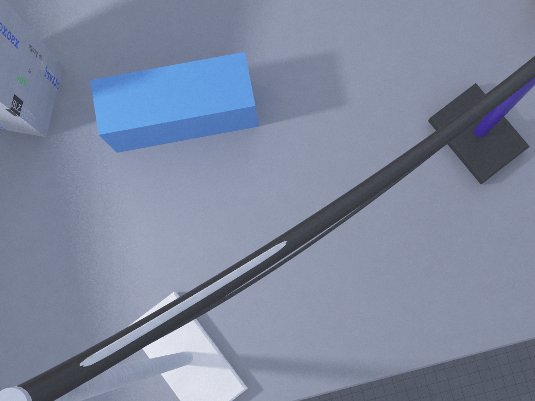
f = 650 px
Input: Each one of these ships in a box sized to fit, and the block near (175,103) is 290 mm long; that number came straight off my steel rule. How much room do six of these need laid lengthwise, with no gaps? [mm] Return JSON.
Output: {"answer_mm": 1740}
